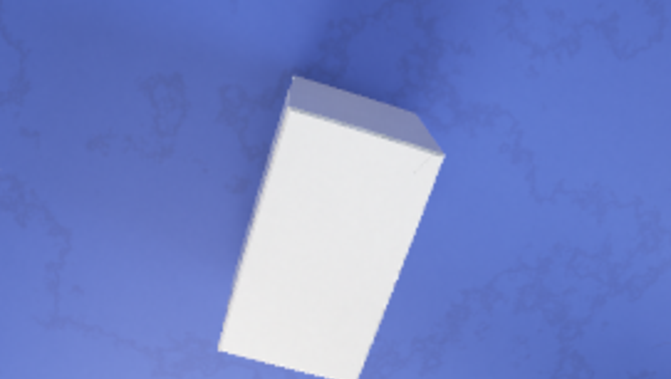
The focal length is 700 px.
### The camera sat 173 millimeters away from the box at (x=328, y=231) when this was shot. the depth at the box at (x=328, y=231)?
173 millimeters

